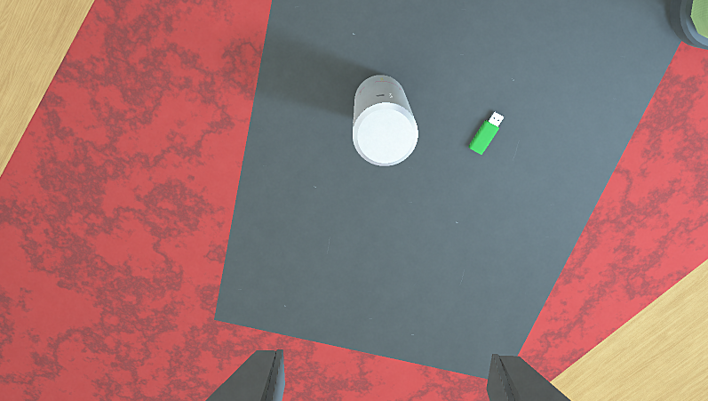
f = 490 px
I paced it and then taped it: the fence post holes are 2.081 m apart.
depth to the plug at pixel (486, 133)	0.517 m
